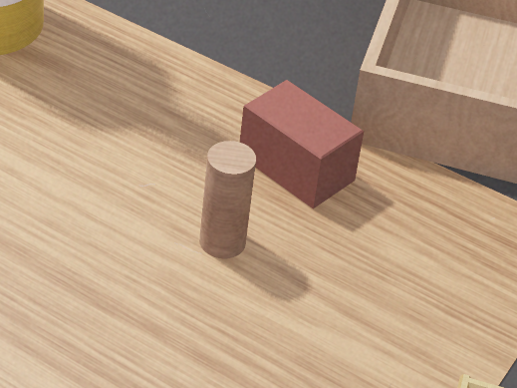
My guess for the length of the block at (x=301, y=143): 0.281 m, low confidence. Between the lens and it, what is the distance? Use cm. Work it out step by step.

Real size ≈ 8.1 cm
Edge pixels: (246, 104), (354, 181)
Size in pixels = √((354 − 246)² + (181 − 104)²) = 133 px
Focal length ≈ 1500 px
Distance from the camera = focal length × real size ÷ size in pixels = 1500 × 8.1 ÷ 133 = 91.4 cm
